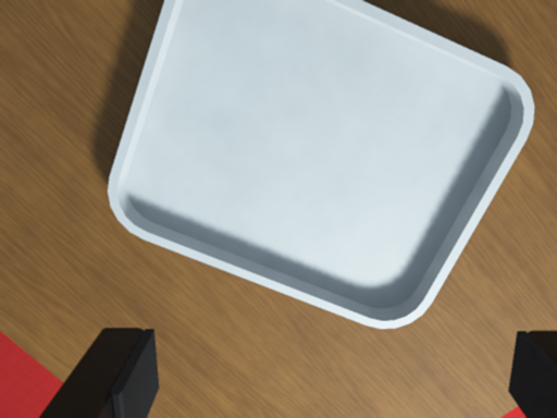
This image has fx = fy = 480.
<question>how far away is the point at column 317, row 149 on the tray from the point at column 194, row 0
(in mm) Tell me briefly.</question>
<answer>Roughly 133 millimetres.</answer>
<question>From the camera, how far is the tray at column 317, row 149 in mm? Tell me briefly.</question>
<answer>Roughly 356 millimetres.</answer>
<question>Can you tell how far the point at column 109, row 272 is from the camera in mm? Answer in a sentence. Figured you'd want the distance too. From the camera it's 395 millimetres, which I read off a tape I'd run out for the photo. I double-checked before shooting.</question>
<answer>That's given as 395 millimetres.</answer>
